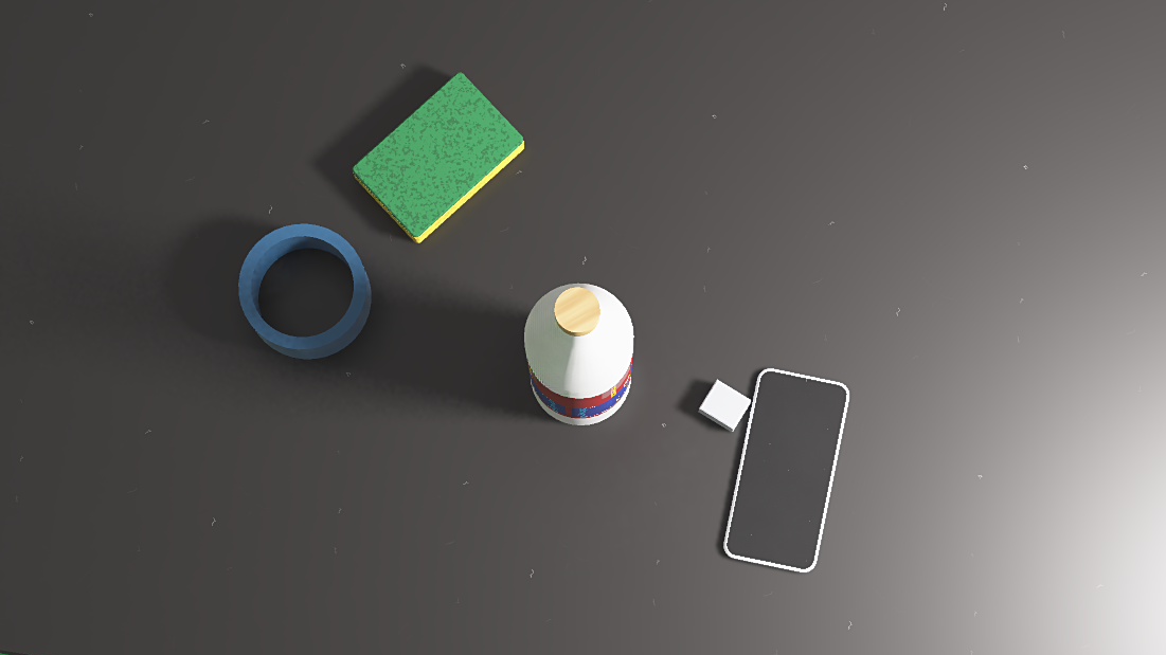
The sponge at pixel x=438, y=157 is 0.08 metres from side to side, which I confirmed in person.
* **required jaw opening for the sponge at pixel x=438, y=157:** 0.08 metres
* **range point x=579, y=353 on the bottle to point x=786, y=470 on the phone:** 0.29 metres
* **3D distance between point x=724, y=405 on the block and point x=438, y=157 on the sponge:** 0.3 metres
